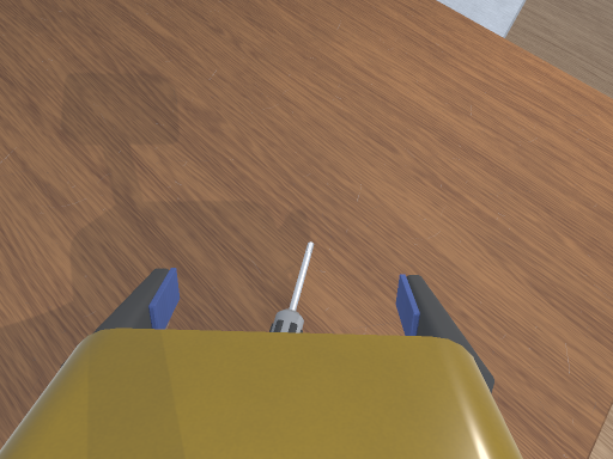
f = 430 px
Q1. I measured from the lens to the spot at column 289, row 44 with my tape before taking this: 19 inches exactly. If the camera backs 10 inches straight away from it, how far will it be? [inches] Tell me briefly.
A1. Going by the figure you gave, it's 29 inches.

